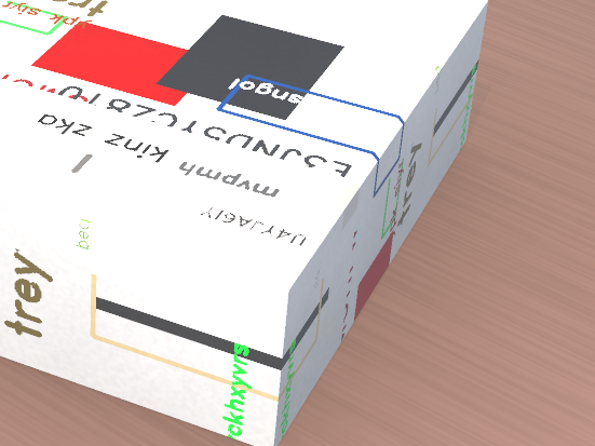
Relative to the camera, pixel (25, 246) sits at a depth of 20.4 centimetres.
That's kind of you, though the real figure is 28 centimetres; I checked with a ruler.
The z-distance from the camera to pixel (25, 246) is 28 centimetres.
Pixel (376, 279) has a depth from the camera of 32 centimetres.
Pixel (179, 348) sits 27.9 centimetres from the camera.
